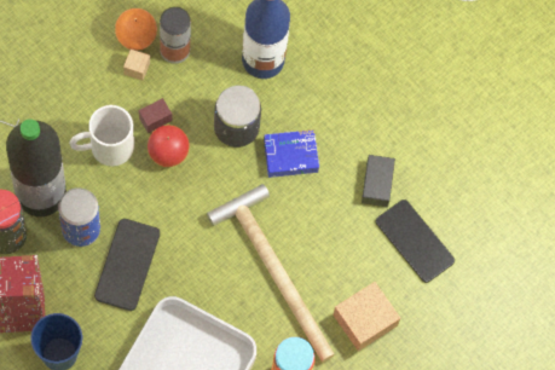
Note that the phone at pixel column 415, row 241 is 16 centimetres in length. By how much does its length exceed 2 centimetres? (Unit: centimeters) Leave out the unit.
14
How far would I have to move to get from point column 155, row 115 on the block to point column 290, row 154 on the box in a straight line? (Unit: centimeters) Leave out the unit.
28
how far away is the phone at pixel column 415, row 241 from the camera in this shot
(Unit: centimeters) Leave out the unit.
418
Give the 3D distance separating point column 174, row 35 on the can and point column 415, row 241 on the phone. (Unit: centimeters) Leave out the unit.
62
